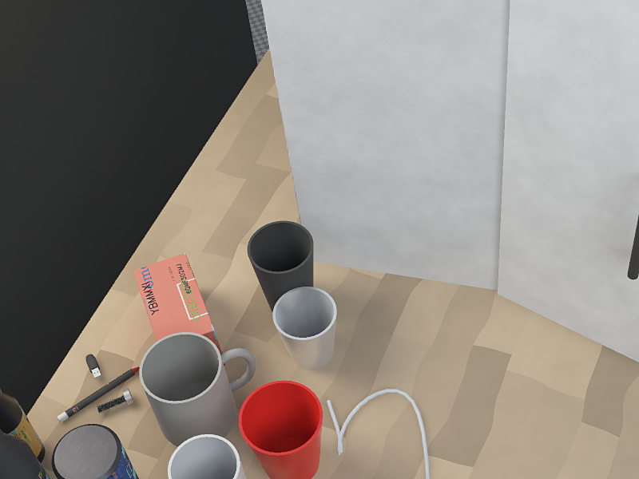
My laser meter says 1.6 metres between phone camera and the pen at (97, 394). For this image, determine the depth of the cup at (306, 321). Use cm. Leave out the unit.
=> 162
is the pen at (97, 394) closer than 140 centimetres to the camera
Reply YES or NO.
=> NO
